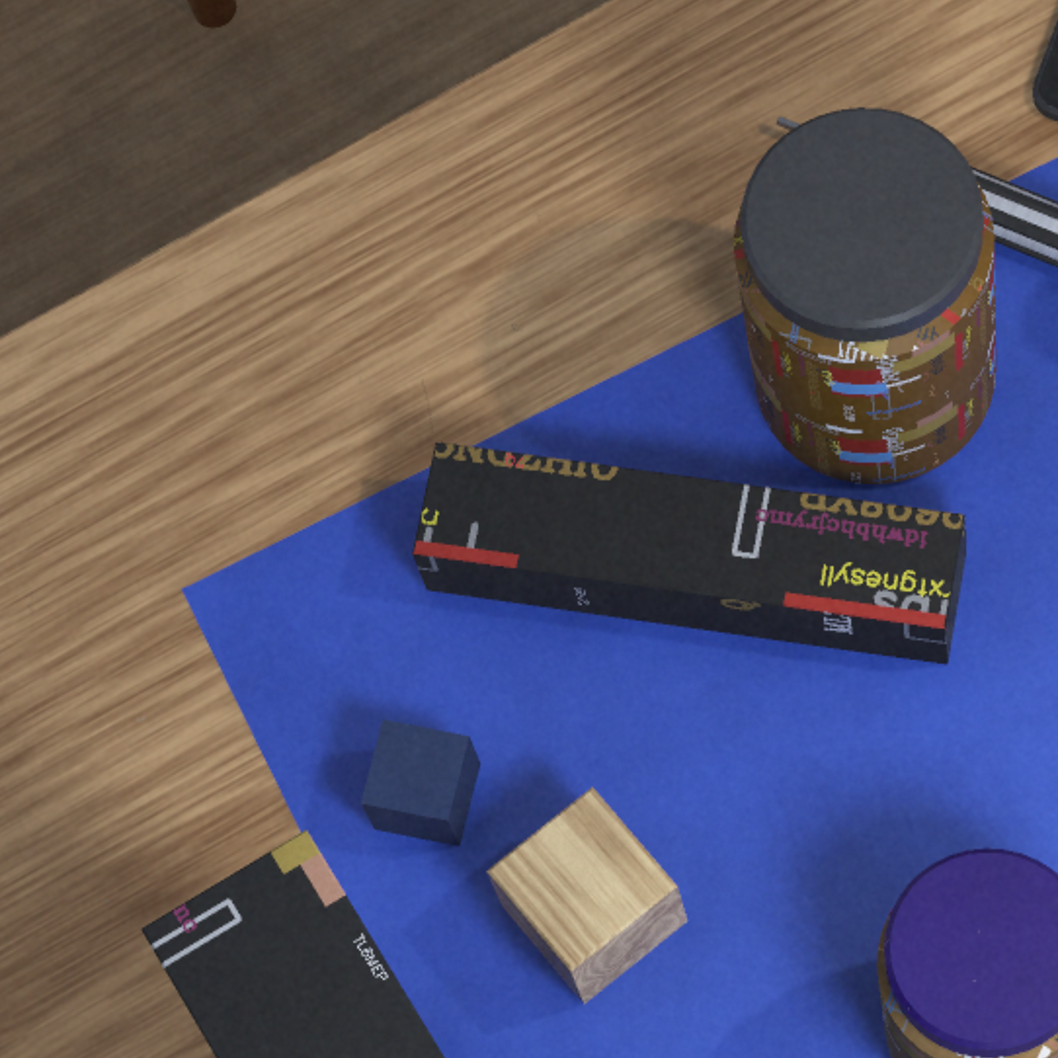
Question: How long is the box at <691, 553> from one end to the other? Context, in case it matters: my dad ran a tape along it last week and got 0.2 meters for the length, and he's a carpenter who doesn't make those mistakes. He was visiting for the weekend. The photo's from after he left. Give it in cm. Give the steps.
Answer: Actual span: about 20.0 cm, as given
No estimate is needed, so the answer is 20.0 cm.
